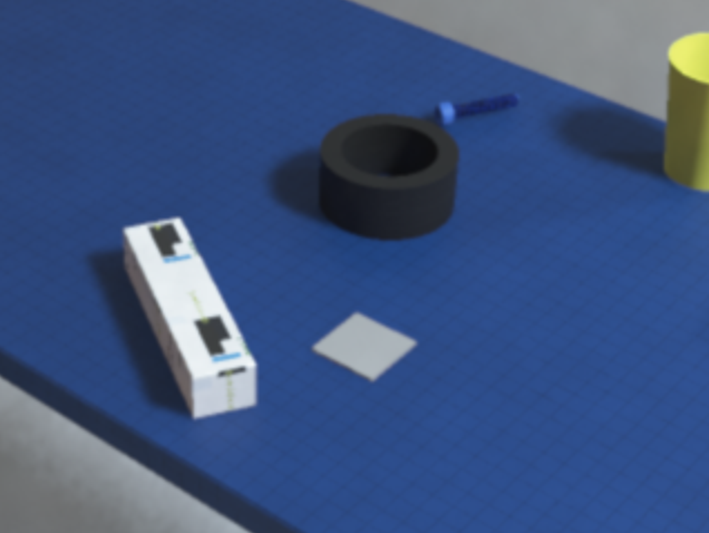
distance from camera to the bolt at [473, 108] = 138.6 cm
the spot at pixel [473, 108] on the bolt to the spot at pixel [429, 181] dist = 17.9 cm
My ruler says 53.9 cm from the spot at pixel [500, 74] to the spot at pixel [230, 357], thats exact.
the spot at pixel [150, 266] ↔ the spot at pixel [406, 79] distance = 42.3 cm
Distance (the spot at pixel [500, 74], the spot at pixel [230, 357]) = 53.9 cm
